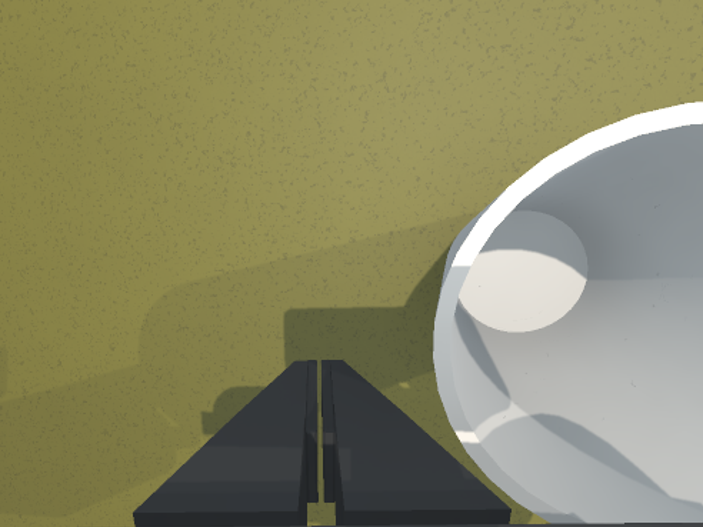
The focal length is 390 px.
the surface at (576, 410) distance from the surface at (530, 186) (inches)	3
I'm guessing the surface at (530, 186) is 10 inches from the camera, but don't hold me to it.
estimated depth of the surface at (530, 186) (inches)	3
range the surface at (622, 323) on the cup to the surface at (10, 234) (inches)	10
